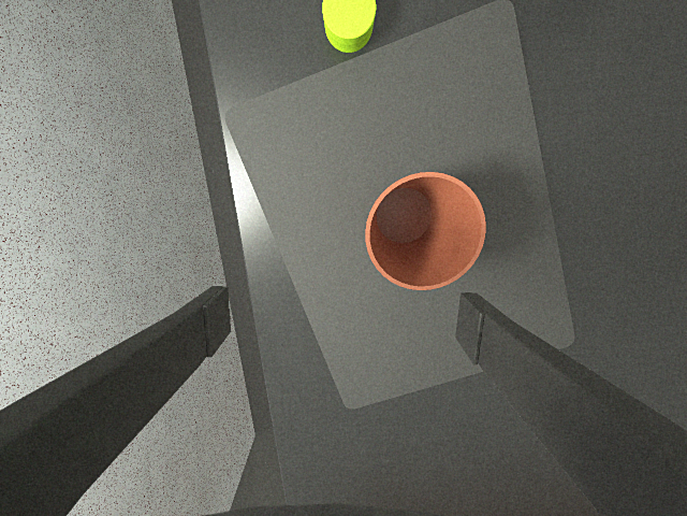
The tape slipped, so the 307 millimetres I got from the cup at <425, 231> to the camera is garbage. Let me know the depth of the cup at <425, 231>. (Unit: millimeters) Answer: 314
